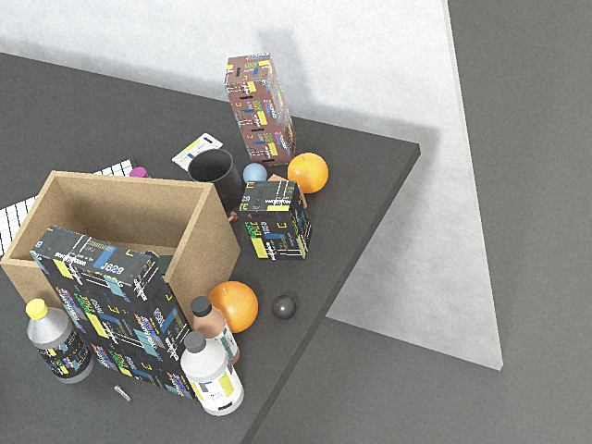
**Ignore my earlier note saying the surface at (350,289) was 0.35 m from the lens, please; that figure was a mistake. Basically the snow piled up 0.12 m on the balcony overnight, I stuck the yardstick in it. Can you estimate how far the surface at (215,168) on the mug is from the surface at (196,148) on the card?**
That's roughly 0.11 m.

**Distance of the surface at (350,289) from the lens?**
2.77 m, roughly.

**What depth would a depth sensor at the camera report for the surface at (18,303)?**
Close to 1.93 m.

